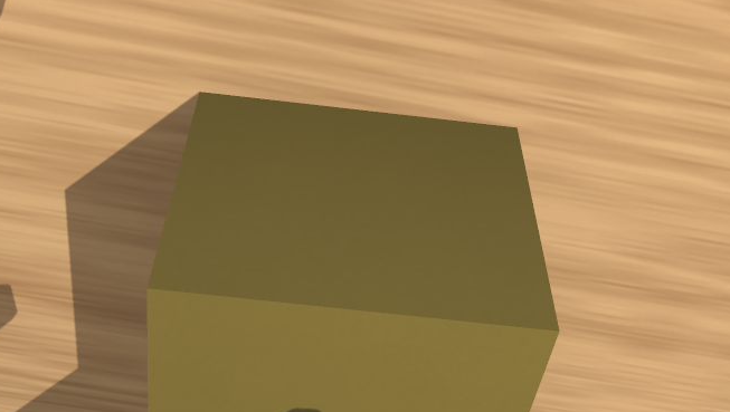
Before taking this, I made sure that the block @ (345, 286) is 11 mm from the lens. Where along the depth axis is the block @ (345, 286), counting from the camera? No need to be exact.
I think there's been a mix-up: it looks like 11 cm, not 11 mm.
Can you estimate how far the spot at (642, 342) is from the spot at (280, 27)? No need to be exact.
Approximately 8 cm
